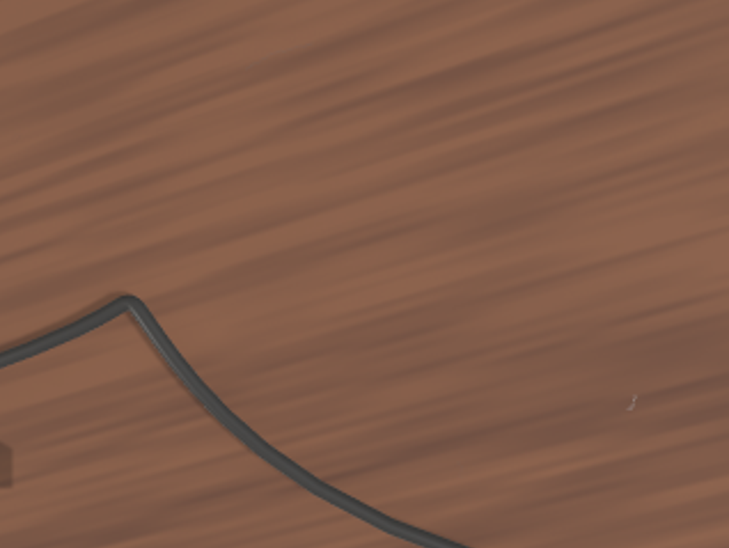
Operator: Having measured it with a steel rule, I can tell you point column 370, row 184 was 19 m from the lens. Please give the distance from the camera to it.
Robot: Roughly 19.2 centimetres. The 19 m figure must have the wrong number or unit.
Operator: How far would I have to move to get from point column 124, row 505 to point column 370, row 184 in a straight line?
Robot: About 10.5 centimetres.
